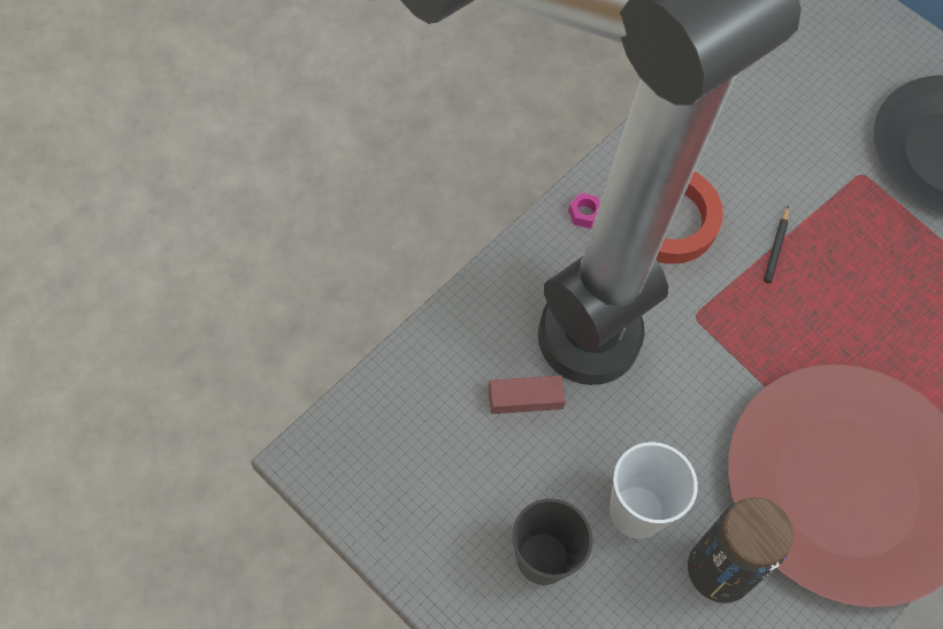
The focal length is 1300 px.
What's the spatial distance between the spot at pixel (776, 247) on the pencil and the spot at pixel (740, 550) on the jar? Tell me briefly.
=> Roughly 16 inches in a straight line.
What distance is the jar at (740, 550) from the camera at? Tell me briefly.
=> It's about 43.7 inches away.
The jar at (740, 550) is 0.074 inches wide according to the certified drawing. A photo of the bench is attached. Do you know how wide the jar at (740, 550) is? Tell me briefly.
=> That 0.074 inches doesn't fit this picture. I'd estimate 2.4 inches.
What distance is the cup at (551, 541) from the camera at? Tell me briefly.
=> Its depth is about 49.4 inches.
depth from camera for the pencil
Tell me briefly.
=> It's about 55 inches away.
